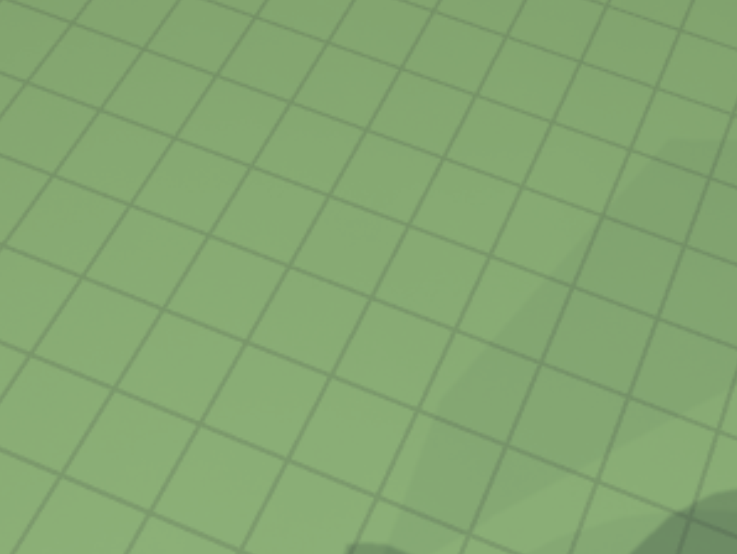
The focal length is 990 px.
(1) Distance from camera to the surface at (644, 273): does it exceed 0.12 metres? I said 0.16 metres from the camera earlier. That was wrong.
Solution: yes
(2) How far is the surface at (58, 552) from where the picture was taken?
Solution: 0.16 metres
